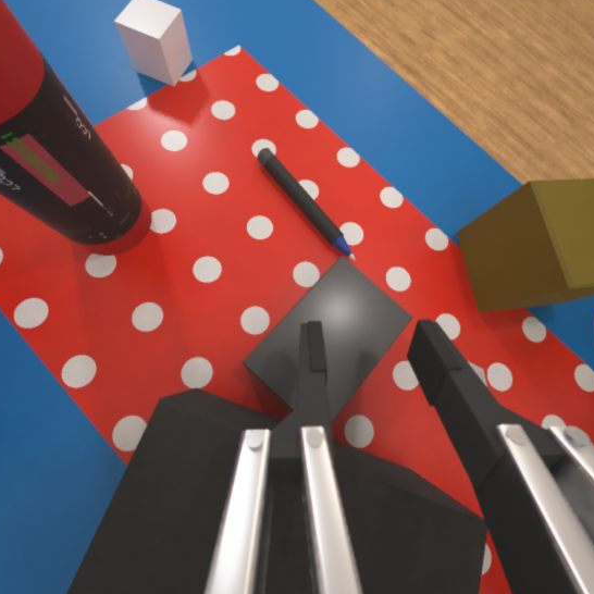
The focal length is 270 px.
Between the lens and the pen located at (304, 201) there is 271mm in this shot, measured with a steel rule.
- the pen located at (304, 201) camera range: 271mm.
